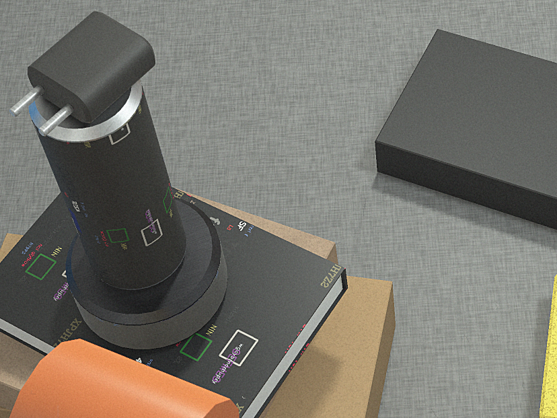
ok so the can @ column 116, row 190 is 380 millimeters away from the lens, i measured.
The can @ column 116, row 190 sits 380 millimeters from the camera.
